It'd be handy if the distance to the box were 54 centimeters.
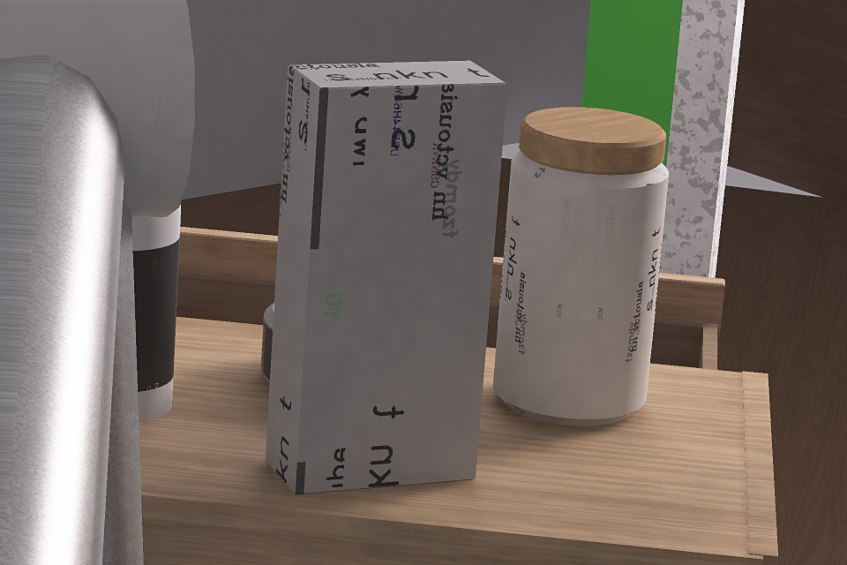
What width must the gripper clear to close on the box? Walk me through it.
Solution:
Depth ≈ 121.0 cm
Endpoints: (276, 272), (490, 284)
Size in the image = √((490 - 276)² + (284 - 272)²) = 214 px
Focal length ≈ 2810 px
Physical size = depth · size in the image / focal length = 121.0 · 214 / 2810 = 9.2 cm
